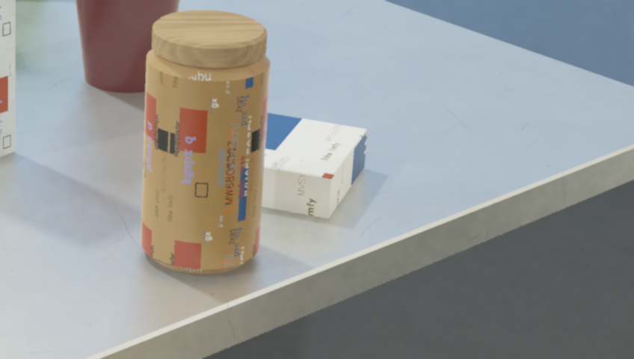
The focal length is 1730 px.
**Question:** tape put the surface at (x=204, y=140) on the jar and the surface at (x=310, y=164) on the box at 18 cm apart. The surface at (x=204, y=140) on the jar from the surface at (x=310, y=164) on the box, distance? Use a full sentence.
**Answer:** Taking depth into account, the surface at (x=204, y=140) on the jar and the surface at (x=310, y=164) on the box are 18 cm apart.

